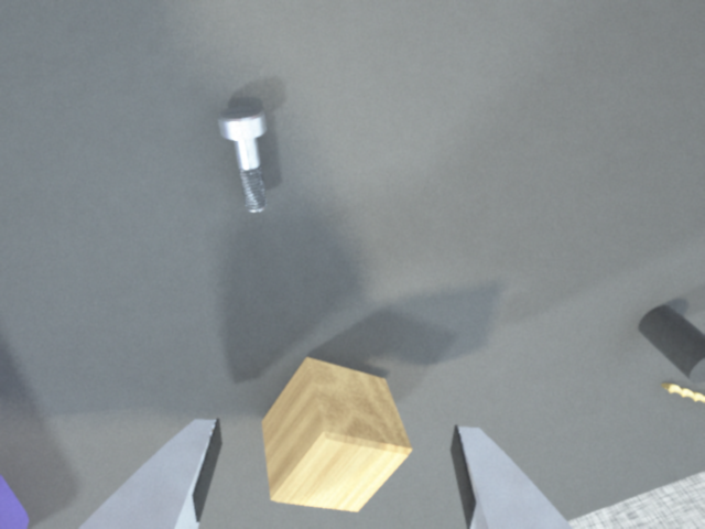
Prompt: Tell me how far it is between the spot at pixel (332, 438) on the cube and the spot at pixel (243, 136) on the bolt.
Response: 7.8 cm

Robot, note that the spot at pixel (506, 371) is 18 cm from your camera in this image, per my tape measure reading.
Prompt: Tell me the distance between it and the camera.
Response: 18 cm

